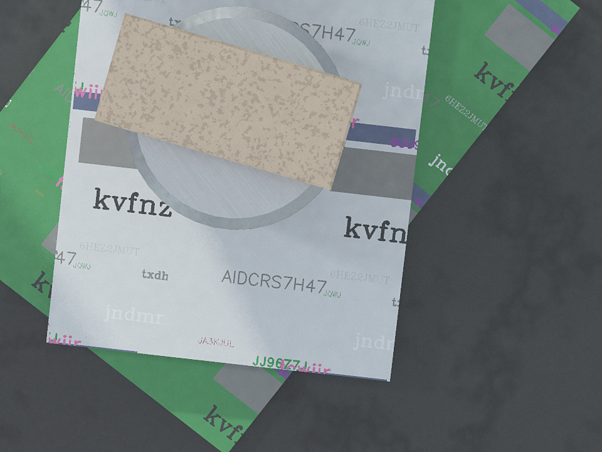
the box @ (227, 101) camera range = 46.4 centimeters
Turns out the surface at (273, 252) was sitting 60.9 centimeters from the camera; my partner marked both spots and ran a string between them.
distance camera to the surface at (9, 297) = 63.4 centimeters
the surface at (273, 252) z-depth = 60.9 centimeters
